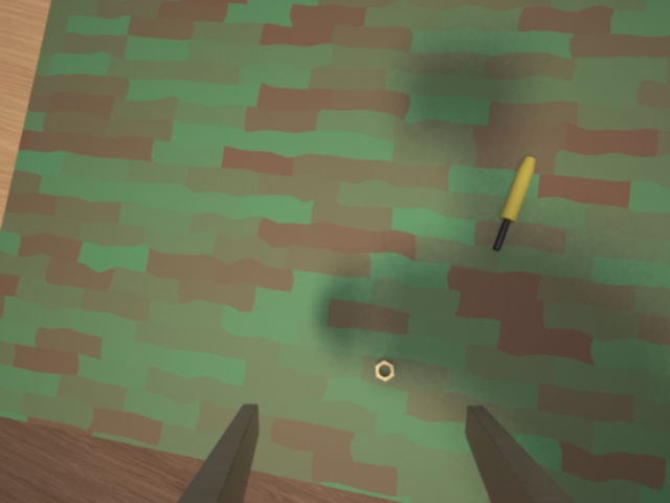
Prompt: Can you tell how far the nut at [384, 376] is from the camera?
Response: 224 millimetres.

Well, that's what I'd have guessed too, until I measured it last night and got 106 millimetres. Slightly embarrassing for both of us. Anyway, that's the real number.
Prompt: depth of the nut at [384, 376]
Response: 106 millimetres.

